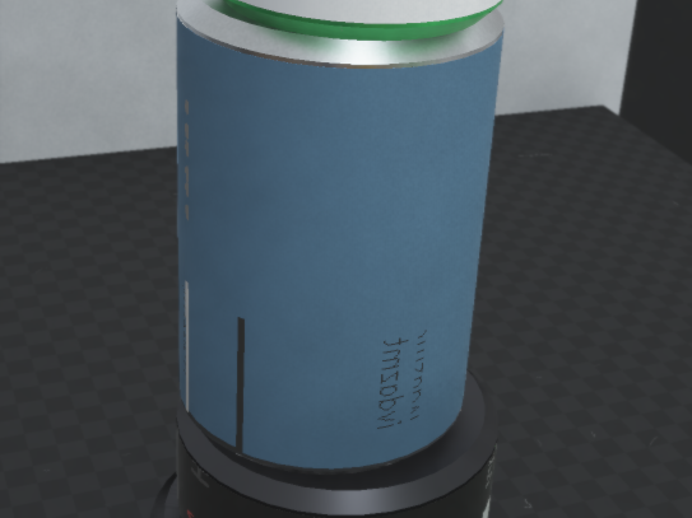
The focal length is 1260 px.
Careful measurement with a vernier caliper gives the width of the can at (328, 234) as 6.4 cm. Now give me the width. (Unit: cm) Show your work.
Physical size ≈ 6.4 cm (your figure)
Answer: 6.4 cm
